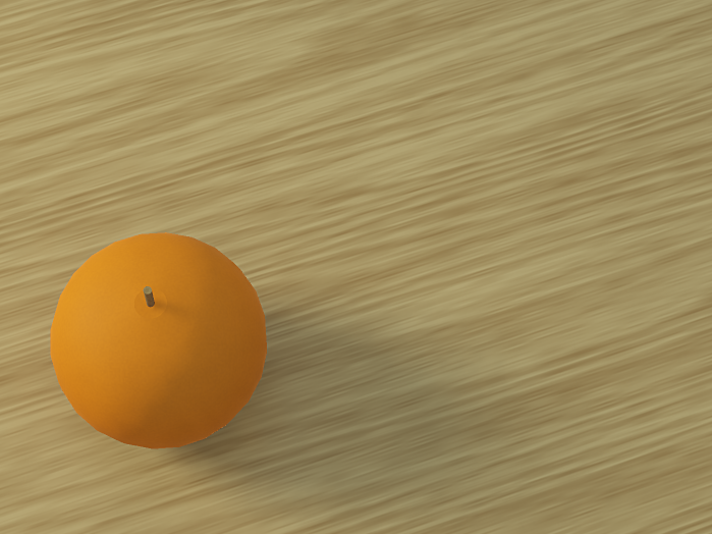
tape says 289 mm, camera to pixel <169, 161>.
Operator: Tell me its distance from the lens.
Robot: 289 mm
